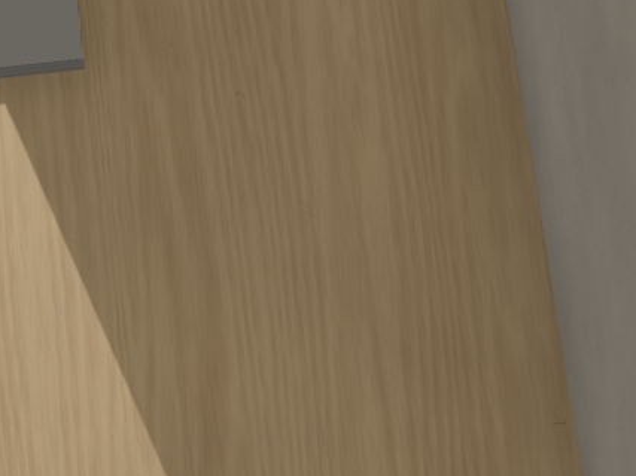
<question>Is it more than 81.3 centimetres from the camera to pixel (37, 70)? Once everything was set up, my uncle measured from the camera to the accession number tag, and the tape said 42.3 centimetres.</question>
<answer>No.</answer>
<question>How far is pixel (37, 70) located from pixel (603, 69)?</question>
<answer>Approximately 16.4 centimetres.</answer>
